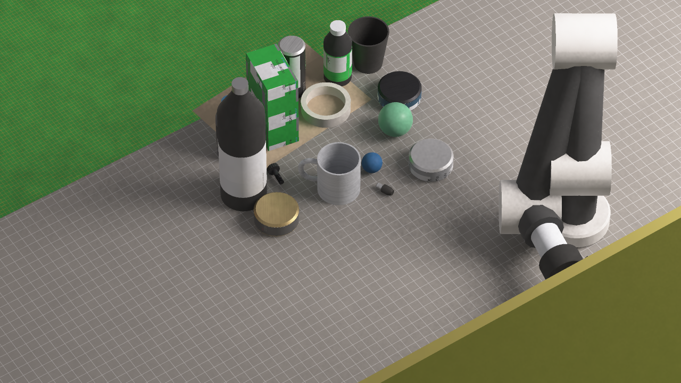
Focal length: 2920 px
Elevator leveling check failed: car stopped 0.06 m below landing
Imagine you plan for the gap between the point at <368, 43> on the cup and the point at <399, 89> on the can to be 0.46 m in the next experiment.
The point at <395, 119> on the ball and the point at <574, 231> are 0.42 m apart.
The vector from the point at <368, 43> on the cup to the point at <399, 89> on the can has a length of 0.14 m.
